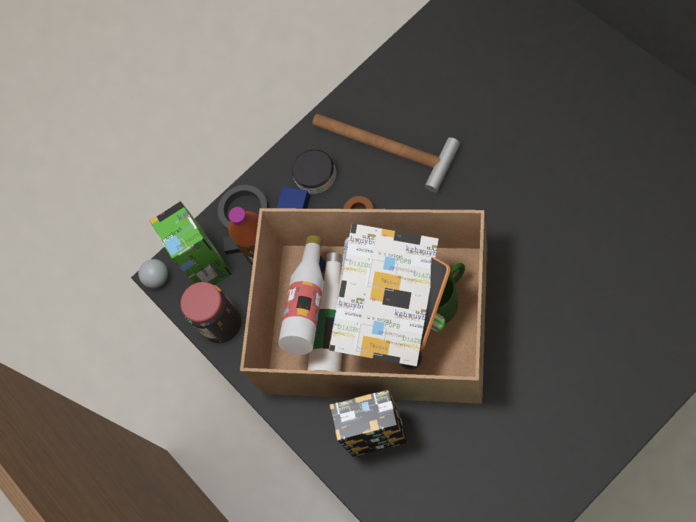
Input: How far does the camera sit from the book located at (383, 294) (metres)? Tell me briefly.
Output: Depth: 1.65 meters.
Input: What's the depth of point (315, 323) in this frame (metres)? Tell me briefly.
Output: The camera is 1.67 meters from point (315, 323).
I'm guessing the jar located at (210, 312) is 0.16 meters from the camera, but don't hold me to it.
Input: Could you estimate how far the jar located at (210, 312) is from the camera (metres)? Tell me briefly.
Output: Around 1.71 meters.
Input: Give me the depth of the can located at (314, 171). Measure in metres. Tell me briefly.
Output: 1.9 meters.
